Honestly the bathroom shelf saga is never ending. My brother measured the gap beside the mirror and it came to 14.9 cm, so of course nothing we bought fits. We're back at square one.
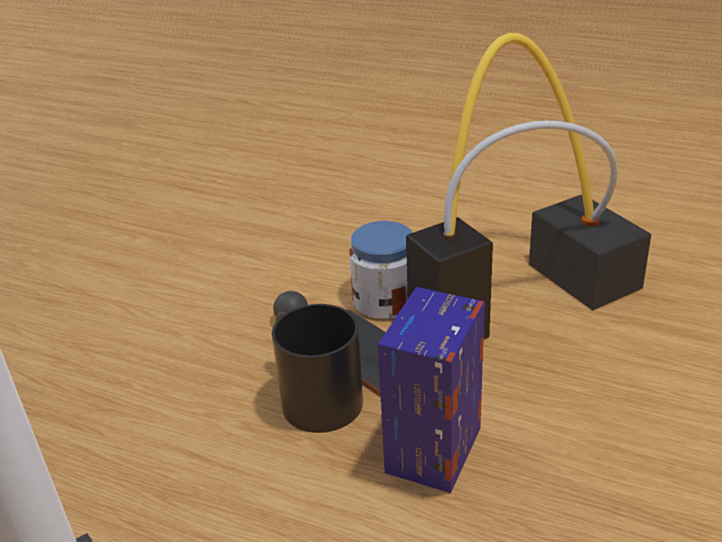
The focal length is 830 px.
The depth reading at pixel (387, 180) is 132.1 cm.
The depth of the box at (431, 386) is 72.7 cm.
